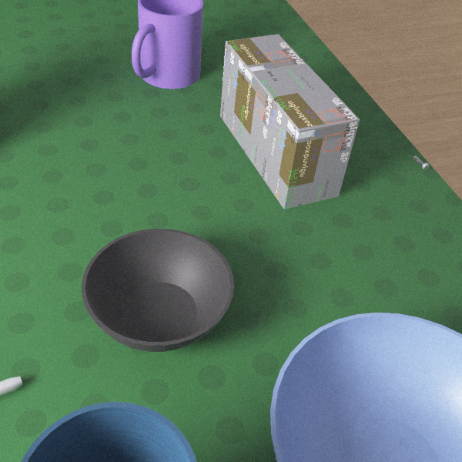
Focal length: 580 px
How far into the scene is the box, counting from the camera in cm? 53.2 centimeters
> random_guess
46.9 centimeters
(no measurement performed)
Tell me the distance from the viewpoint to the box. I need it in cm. 53.2 centimeters
